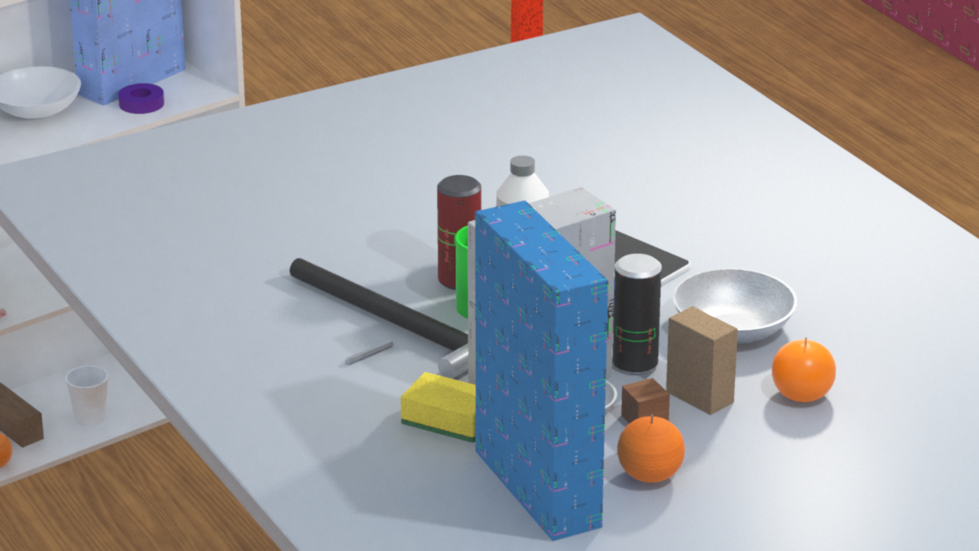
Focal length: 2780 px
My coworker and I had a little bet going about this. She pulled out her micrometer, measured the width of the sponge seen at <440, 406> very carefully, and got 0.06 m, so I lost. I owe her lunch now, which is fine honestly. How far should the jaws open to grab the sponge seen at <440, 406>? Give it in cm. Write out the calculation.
Physical size = 6.0 cm, as given
So the width is 6.0 cm.
